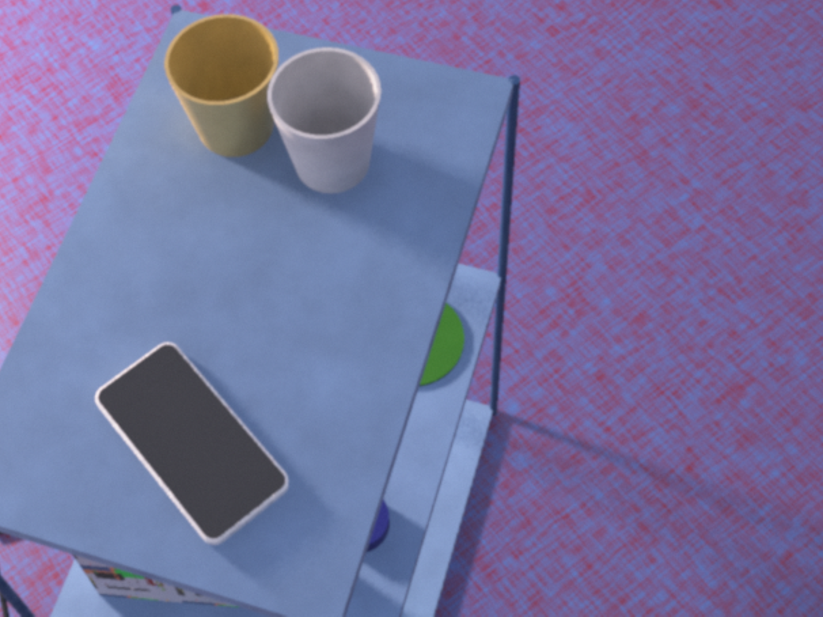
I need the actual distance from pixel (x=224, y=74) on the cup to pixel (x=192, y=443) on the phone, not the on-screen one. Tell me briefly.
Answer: Looks like 30.8 centimetres.
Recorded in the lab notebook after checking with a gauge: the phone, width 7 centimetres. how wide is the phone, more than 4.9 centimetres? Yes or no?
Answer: Yes
